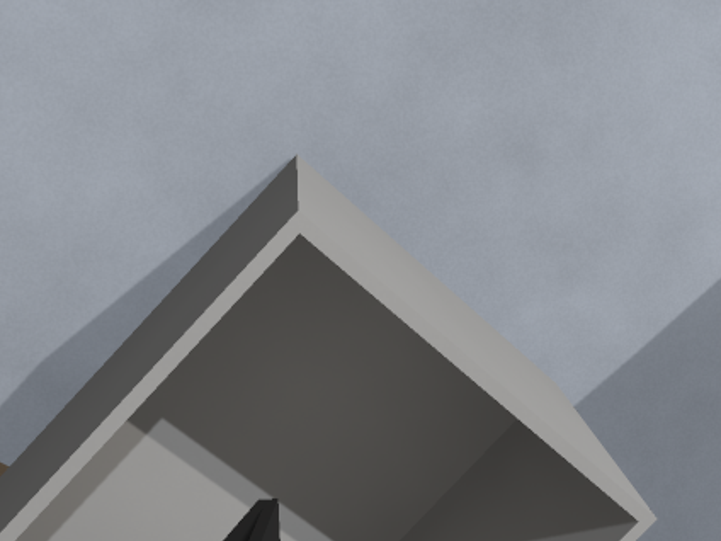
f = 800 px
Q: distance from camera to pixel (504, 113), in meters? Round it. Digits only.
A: 0.19
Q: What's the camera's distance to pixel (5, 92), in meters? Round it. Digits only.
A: 0.18
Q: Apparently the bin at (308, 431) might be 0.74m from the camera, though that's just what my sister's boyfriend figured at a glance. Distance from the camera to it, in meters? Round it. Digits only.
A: 0.2
